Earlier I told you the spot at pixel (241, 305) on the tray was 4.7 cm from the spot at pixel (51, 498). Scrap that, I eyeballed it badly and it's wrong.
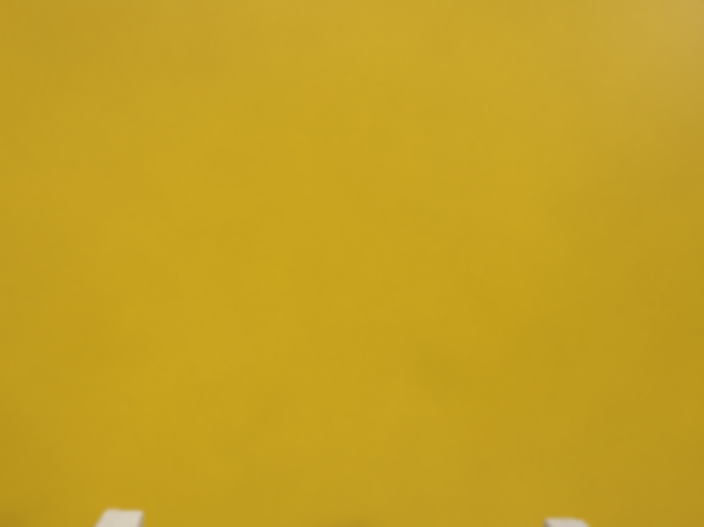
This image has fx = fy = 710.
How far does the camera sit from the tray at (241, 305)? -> about 12.8 cm
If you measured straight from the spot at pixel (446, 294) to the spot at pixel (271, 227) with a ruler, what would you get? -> about 3.4 cm
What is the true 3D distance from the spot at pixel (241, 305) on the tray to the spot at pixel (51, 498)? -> about 5.3 cm
